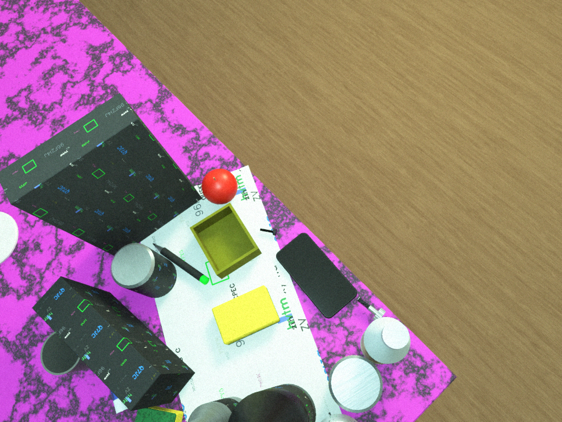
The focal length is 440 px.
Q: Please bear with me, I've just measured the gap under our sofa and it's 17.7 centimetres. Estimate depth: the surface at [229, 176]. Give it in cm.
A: 79.3 centimetres or so.
